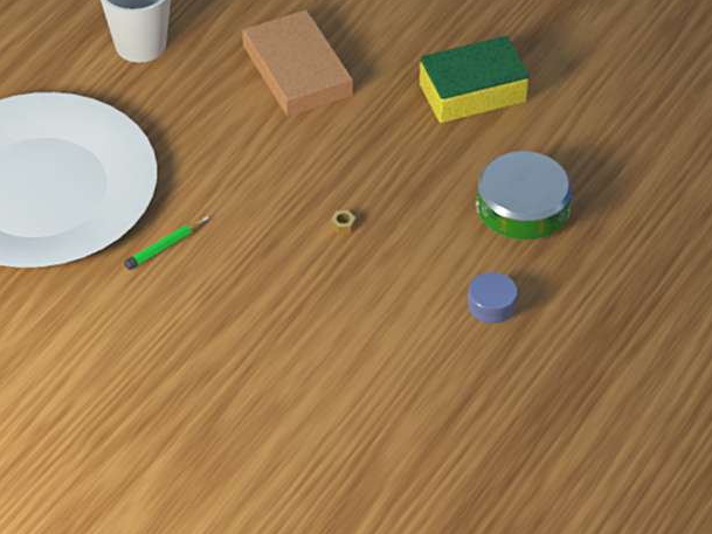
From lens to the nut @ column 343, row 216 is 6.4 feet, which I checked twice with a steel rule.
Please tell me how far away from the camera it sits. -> 6.4 feet
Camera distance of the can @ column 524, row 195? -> 6.3 feet
